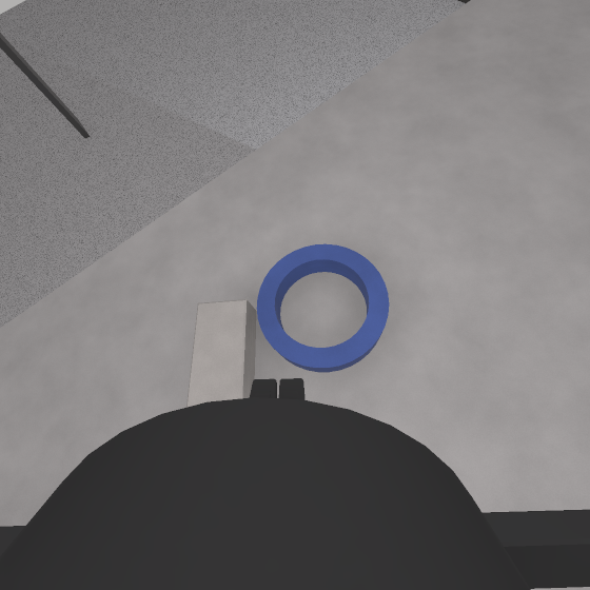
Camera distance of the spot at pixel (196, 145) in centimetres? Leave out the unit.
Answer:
168.7
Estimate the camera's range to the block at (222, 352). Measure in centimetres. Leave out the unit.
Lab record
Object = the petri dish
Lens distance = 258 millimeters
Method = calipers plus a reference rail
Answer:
22.6
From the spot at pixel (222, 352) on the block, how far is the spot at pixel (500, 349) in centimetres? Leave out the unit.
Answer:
21.4
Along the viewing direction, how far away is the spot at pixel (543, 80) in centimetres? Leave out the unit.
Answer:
32.1
